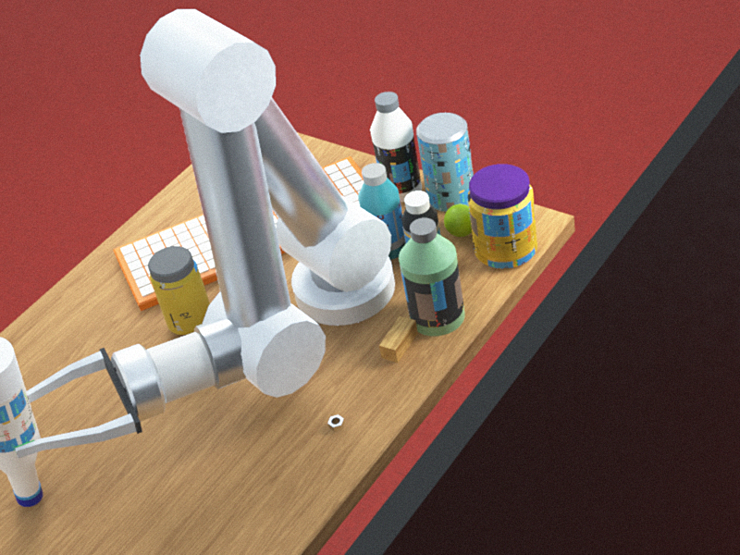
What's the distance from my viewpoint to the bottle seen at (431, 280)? Relative to the camera, the bottle seen at (431, 280) sits at a depth of 4.8 feet.
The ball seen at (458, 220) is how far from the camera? Seen from the camera, the ball seen at (458, 220) lies at a depth of 5.3 feet.
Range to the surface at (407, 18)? Along the camera's viewing axis, the surface at (407, 18) is 12.4 feet out.
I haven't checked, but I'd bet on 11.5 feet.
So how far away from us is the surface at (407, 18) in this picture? Measured from the camera, the surface at (407, 18) is 12.4 feet away.
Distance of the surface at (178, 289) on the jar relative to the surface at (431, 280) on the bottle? As the crow flies, the surface at (431, 280) on the bottle to the surface at (178, 289) on the jar is 1 foot.
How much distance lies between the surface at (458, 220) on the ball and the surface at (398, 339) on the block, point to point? The surface at (458, 220) on the ball and the surface at (398, 339) on the block are 0.7 feet apart.
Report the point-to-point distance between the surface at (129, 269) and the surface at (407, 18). The surface at (129, 269) and the surface at (407, 18) are 7.5 feet apart.
